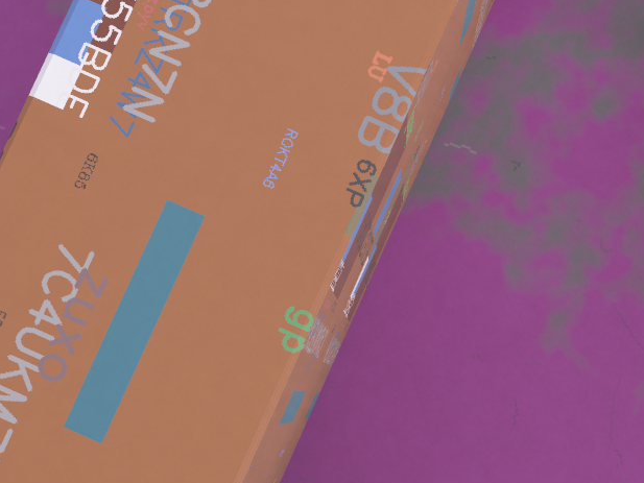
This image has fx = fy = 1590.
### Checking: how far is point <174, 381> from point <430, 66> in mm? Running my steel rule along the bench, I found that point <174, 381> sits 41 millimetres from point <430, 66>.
41 millimetres

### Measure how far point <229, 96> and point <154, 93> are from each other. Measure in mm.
7 millimetres

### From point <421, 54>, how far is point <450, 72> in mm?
47 millimetres

